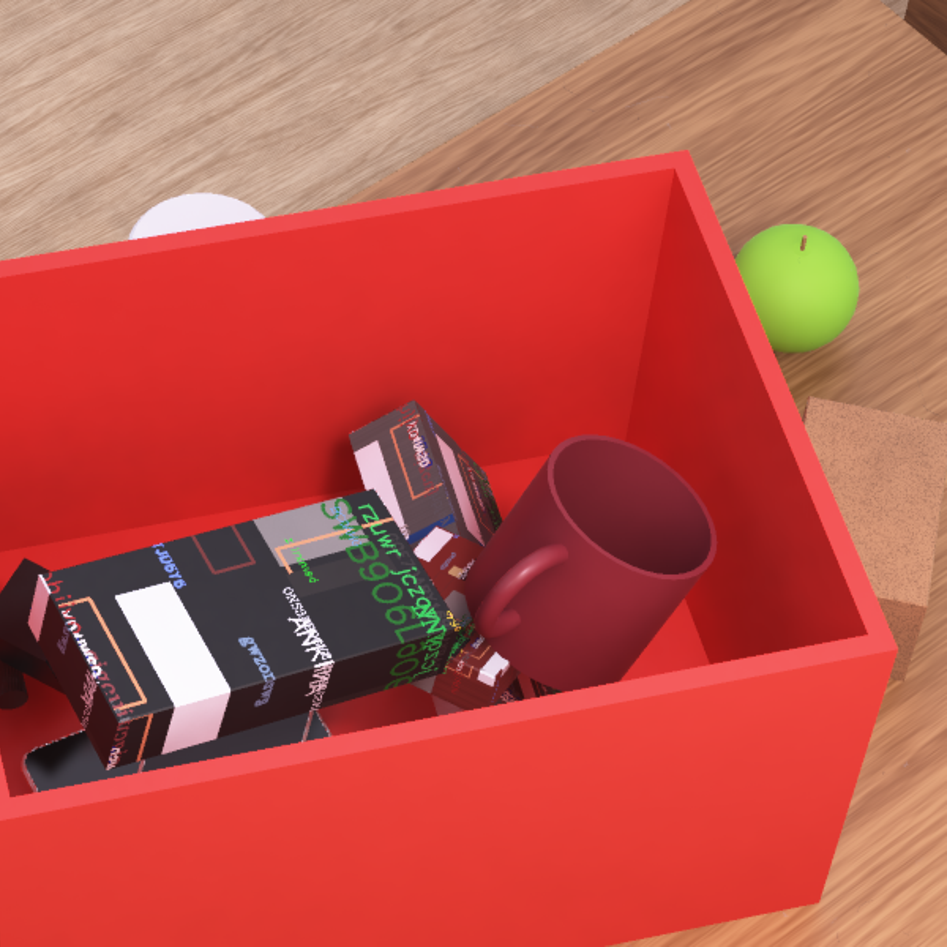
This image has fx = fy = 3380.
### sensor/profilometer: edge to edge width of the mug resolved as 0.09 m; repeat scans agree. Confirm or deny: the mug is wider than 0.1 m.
No

